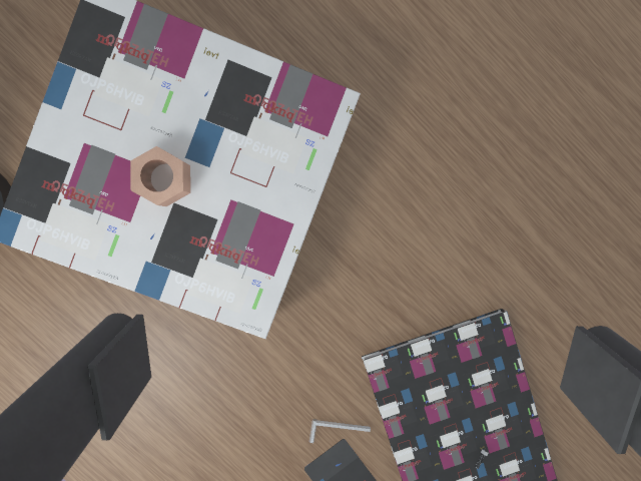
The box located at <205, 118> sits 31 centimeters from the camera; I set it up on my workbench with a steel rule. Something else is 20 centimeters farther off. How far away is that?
Going by the figure you gave, it's 51 centimeters.

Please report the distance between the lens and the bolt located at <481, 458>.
The depth is 40.2 centimeters.

